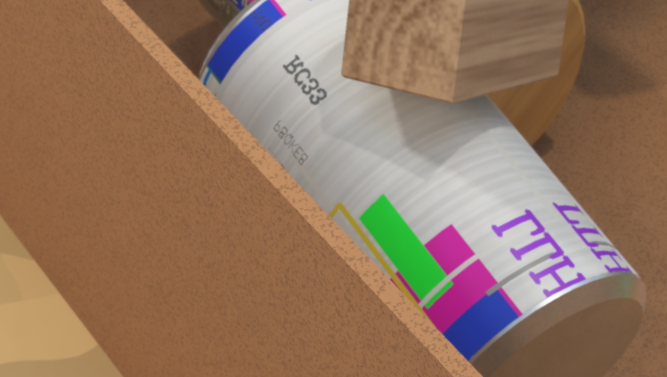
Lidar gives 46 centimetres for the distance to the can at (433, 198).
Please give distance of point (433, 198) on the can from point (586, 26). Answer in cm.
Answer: ~21.3 centimeters
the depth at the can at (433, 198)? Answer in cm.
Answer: 46 centimeters
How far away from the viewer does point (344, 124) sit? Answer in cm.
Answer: ~47.4 centimeters
